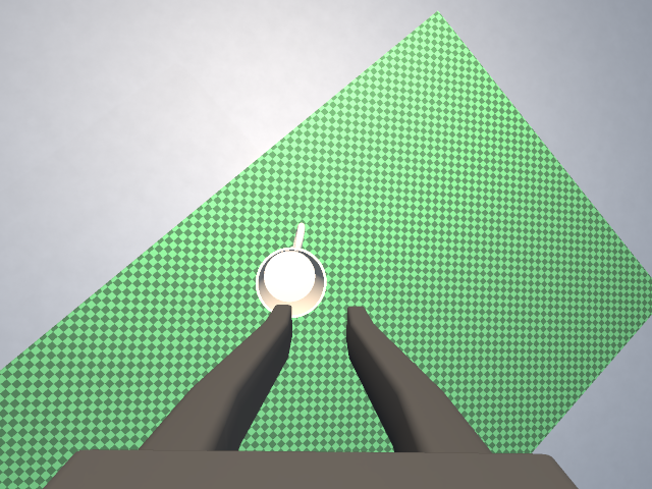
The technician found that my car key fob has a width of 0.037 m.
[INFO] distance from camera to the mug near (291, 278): 0.477 m
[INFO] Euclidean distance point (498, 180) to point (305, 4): 1.211 m
